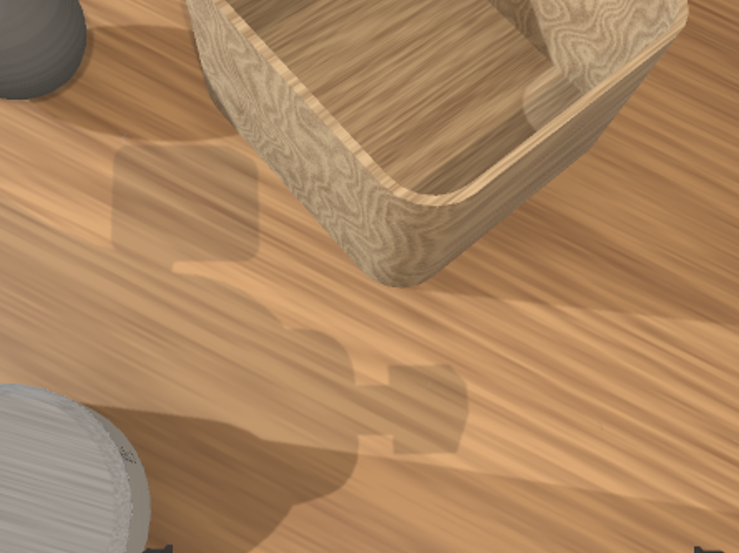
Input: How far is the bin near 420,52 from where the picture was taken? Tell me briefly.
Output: About 0.305 metres.
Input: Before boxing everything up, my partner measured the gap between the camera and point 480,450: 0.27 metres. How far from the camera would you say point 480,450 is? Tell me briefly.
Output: 0.27 metres from the camera.
